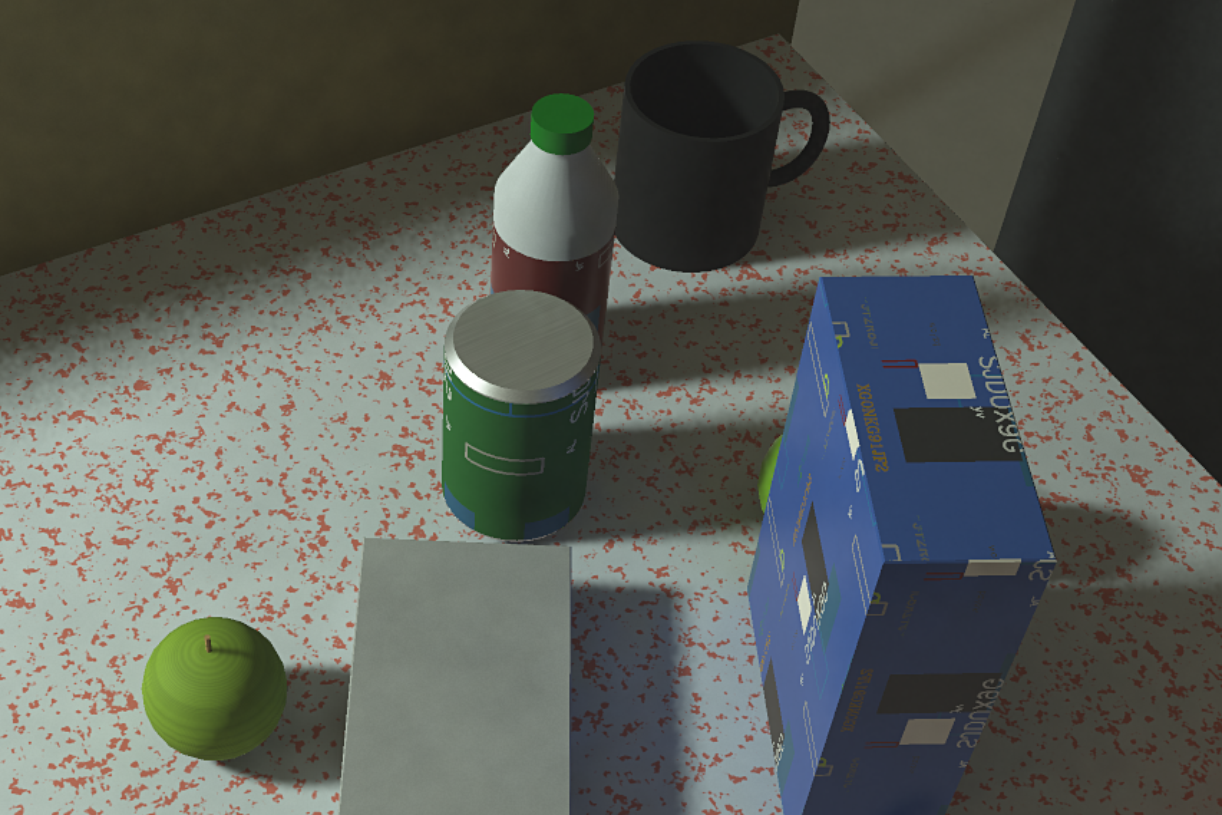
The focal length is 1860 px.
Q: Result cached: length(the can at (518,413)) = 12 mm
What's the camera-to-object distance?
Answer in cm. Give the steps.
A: 12 mm can't be right, so I'll go by the picture.
Physical size ≈ 12.4 cm
Endpoints: (509, 539), (526, 290)
Size in the image = sqrt((526 - 509)^2 + (539 - 290)^2) = 250 px
Depth = focal length * physical size / size in the image = 1860 * 12.4 / 250 = 92.3 cm
